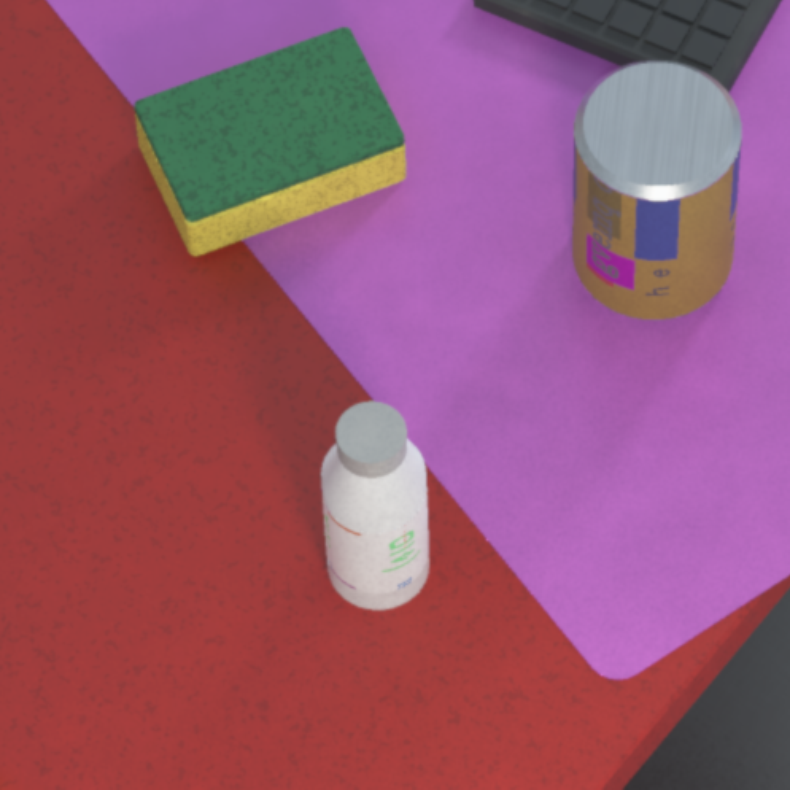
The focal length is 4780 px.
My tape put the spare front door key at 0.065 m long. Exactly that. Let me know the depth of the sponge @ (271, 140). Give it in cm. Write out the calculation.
Actual size ≈ 11.3 cm
Edges: (155, 182), (385, 98)
Apparent size = √((385 − 155)² + (182 − 98)²) = 245 px
Depth = focal length × actual size ÷ apparent size = 4780 × 11.3 ÷ 245 = 220.5 cm
